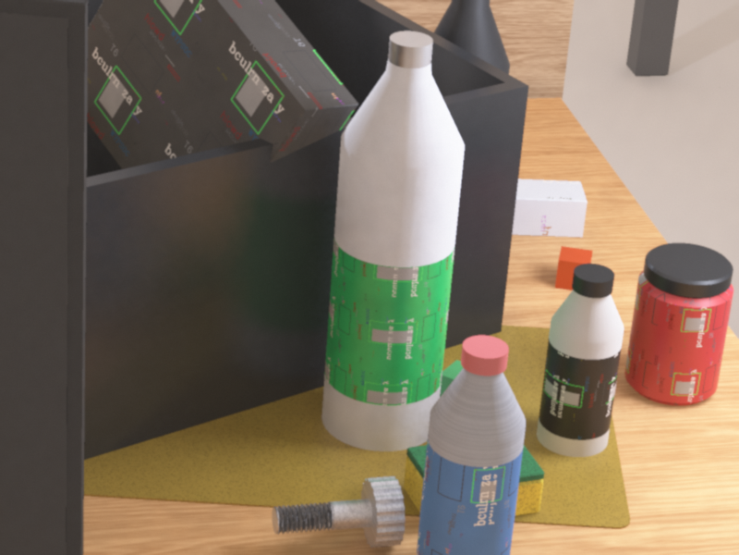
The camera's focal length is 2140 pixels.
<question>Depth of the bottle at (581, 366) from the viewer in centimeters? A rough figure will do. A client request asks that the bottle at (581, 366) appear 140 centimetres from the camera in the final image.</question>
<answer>157</answer>
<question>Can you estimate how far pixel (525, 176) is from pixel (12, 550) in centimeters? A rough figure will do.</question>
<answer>87</answer>
